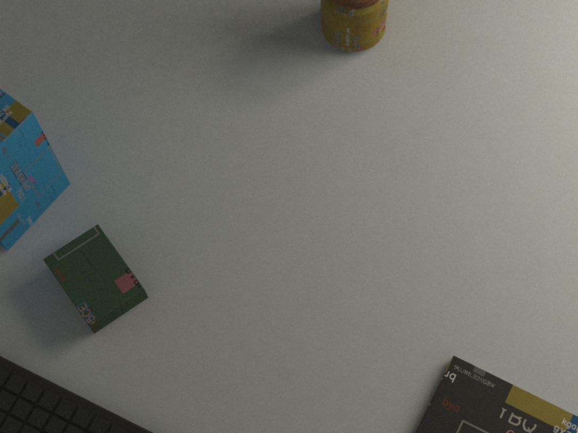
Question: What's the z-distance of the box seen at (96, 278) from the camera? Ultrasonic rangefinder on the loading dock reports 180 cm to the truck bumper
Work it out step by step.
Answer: True size ≈ 6.5 cm
Endpoints: (68, 296), (123, 259)
Size in pixels = √((123 − 68)² + (296 − 259)²) = 66 px
Focal length ≈ 1050 px
Depth = focal length × true size ÷ size in pixels = 1050 × 6.5 ÷ 66 = 103.4 cm
